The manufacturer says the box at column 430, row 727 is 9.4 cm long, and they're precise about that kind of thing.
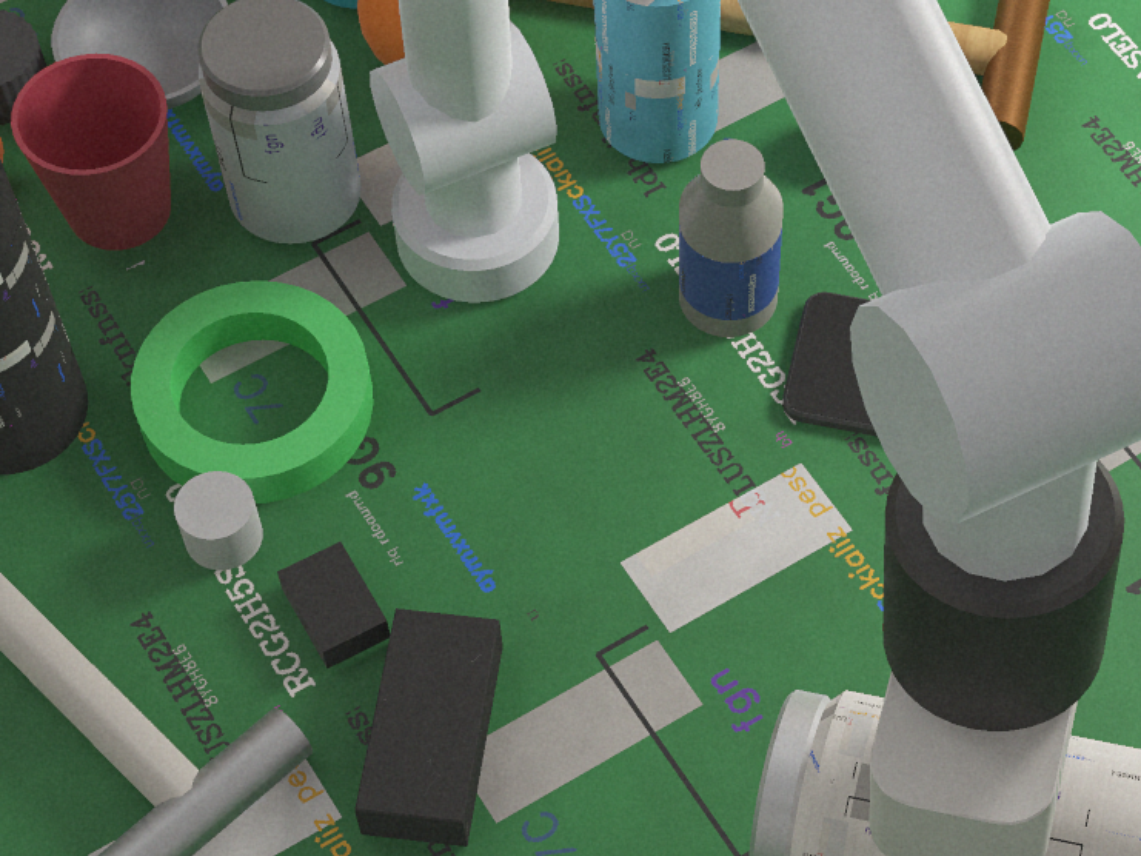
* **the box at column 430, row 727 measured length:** 9.4 cm.
